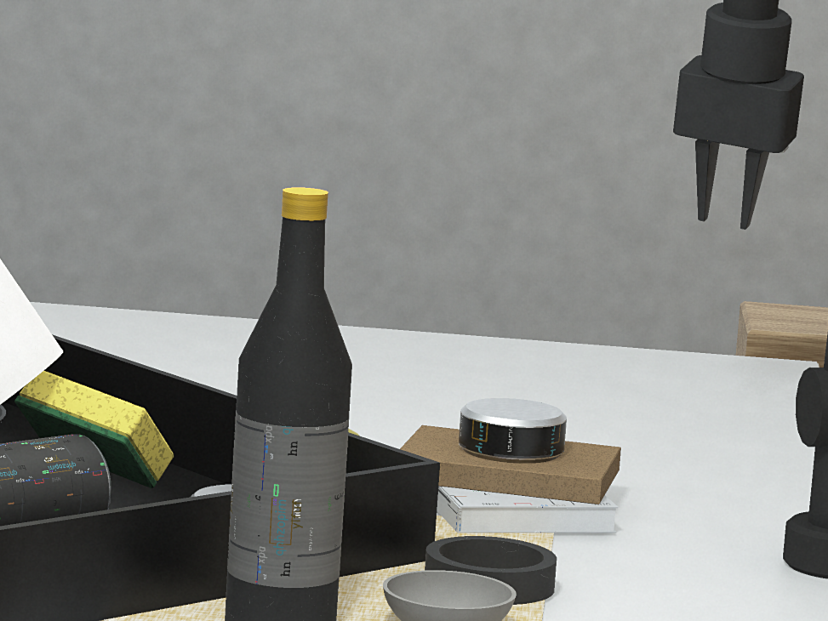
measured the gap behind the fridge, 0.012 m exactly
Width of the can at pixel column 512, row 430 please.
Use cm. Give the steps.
Depth ≈ 233.4 cm
Edges: (460, 426), (565, 434)
Size in pixels = √((565 − 460)² + (434 − 426)²) = 105 px
Focal length ≈ 2940 px
Physical size = depth × size in pixels ÷ focal length = 233.4 × 105 ÷ 2940 = 8.3 cm
